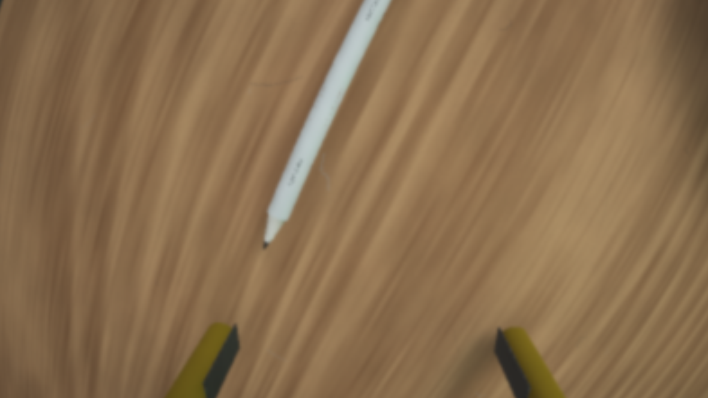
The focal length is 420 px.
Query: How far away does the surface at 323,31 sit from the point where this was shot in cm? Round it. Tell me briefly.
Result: The camera is 13 cm from the surface at 323,31.
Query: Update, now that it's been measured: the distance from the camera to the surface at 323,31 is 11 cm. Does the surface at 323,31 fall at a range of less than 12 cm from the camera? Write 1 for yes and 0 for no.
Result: 1
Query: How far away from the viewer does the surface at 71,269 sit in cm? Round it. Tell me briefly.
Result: 13 cm.
